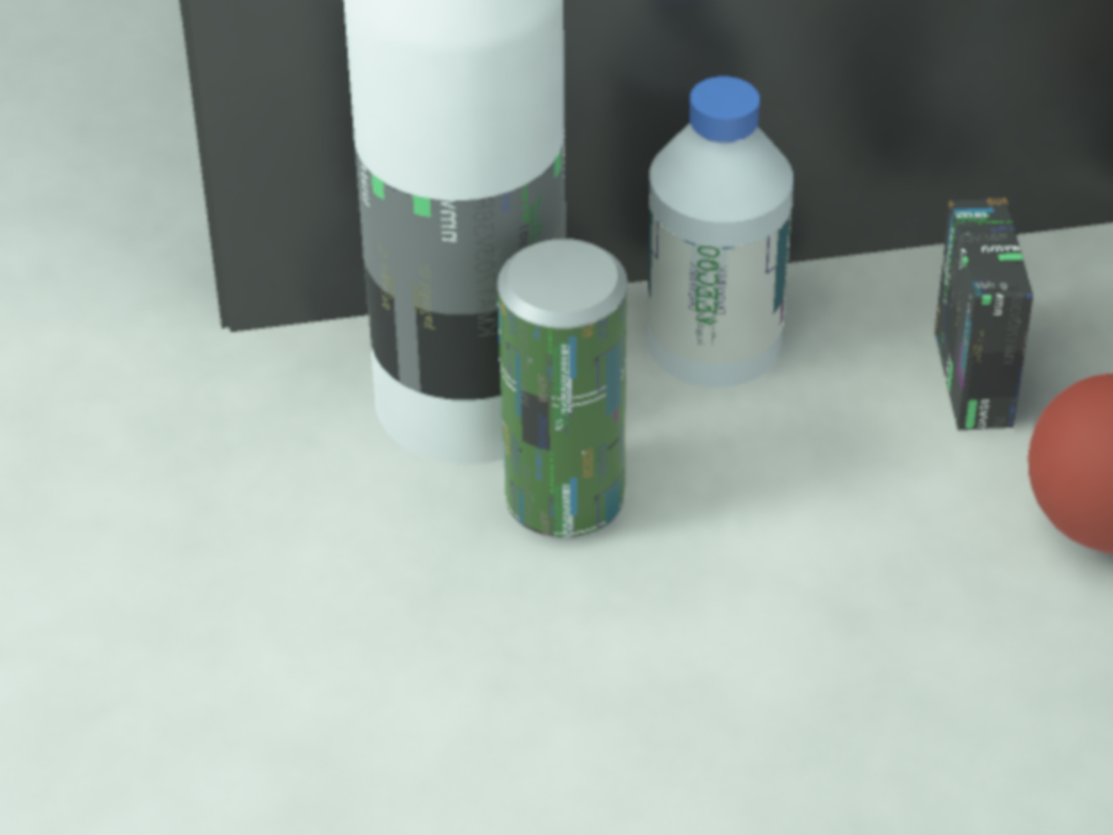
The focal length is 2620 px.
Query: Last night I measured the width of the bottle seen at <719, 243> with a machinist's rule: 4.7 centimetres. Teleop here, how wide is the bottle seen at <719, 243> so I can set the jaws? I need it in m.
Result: 0.047 metres
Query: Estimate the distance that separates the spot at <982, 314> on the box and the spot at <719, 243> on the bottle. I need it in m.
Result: ~0.091 metres
